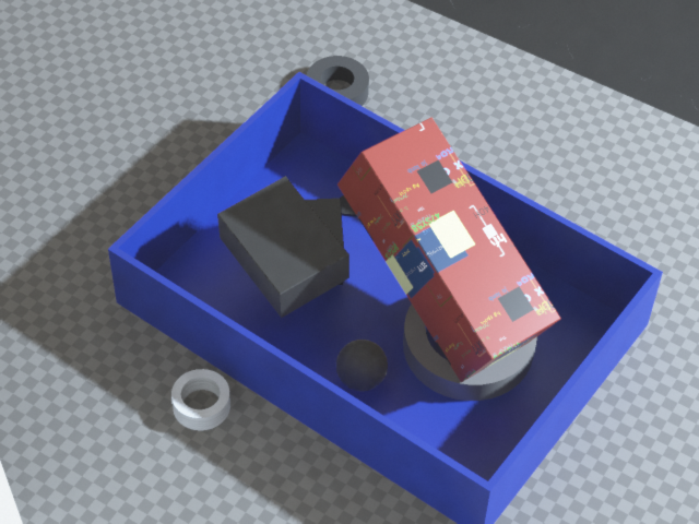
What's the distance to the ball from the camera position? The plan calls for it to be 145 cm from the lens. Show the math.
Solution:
Physical size ≈ 4.1 cm
Opposite edges: (336, 365), (387, 365)
Size in the image = 387 - 336 = 51 px
Focal length ≈ 1590 px
Depth = focal length * physical size / size in the image = 1590 * 4.1 / 51 = 127.8 cm
